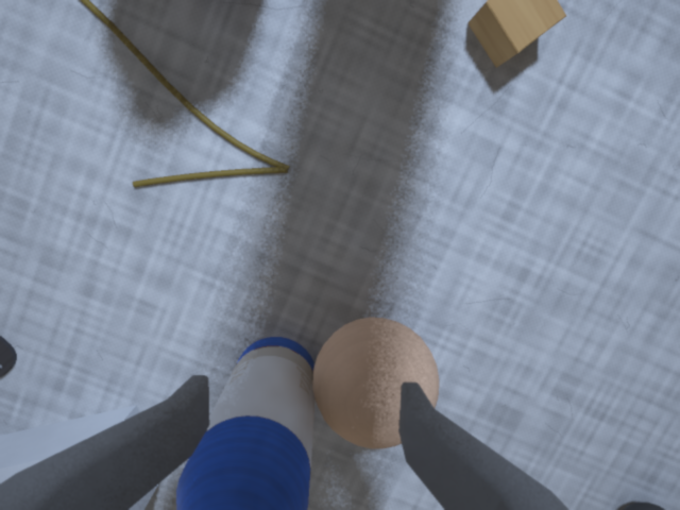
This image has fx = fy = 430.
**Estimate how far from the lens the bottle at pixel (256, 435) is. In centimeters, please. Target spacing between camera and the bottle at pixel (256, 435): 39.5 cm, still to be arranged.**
16

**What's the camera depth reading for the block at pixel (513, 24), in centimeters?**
20.9

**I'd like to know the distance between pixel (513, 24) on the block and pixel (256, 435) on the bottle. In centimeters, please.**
21.7

